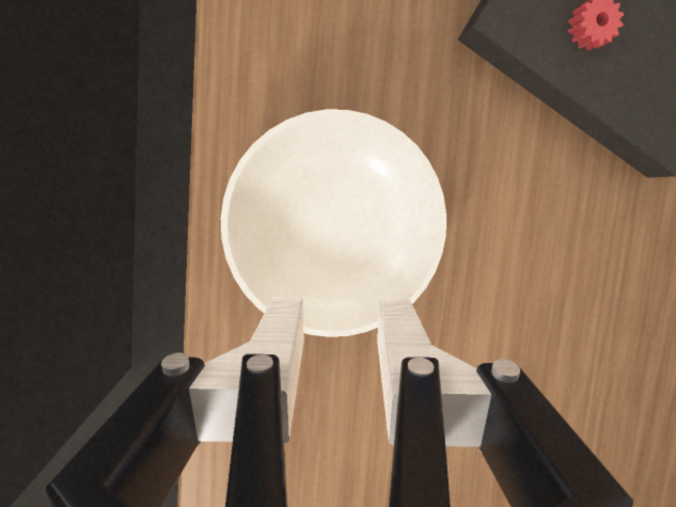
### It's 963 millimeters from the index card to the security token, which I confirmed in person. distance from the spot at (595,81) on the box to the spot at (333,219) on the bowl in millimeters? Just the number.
157

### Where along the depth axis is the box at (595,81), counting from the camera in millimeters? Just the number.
229

